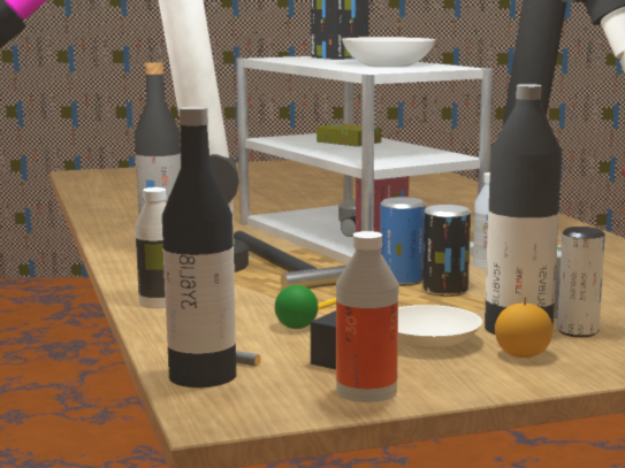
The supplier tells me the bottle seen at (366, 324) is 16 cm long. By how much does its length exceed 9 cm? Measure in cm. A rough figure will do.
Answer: 7
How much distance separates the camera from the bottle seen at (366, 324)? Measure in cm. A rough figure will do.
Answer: 100
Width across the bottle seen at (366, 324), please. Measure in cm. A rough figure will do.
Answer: 6
